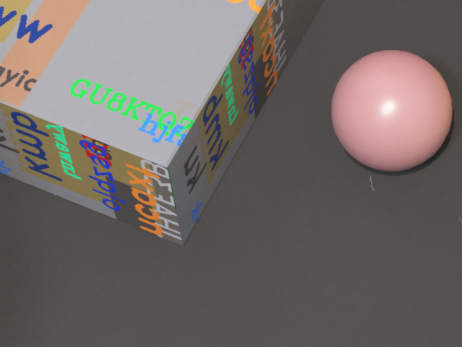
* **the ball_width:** 3.9 centimetres
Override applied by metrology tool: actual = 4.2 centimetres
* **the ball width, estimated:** 4.2 centimetres
